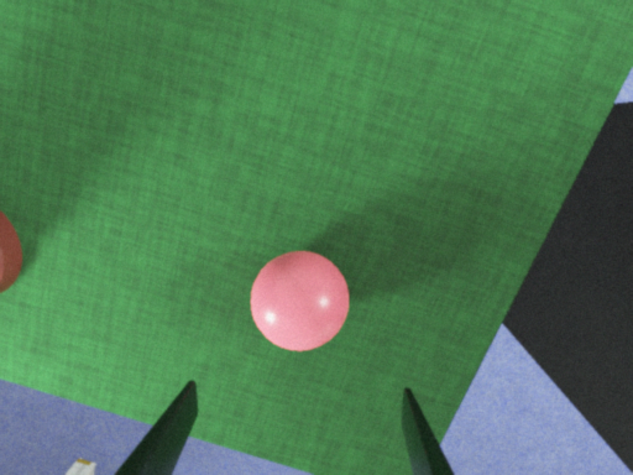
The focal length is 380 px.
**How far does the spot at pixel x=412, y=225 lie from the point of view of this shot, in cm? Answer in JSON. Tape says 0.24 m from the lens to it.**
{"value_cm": 24}

